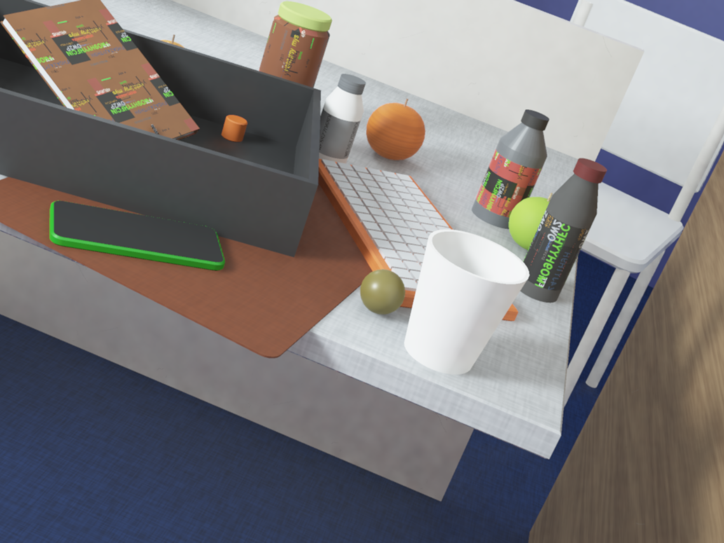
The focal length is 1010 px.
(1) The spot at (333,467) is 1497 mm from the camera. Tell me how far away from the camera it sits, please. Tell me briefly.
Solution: The distance from the camera to the spot at (333,467) is 1497 mm.
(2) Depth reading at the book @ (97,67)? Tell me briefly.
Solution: Relative to the camera, the book @ (97,67) sits at a depth of 829 mm.
